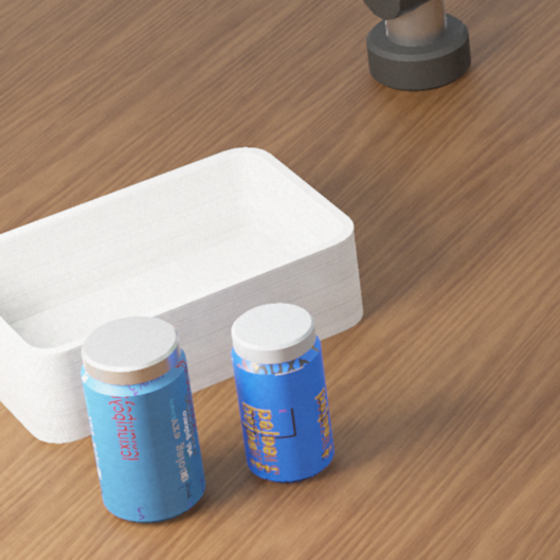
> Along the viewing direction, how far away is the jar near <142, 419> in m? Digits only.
2.11
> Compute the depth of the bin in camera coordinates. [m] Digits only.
2.43
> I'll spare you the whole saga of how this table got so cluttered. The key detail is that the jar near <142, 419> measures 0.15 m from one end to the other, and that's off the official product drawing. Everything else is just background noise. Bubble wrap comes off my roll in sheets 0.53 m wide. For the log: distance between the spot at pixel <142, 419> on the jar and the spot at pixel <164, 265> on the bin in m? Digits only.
0.37
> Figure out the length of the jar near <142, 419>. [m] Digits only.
0.15
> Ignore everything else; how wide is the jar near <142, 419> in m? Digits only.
0.07
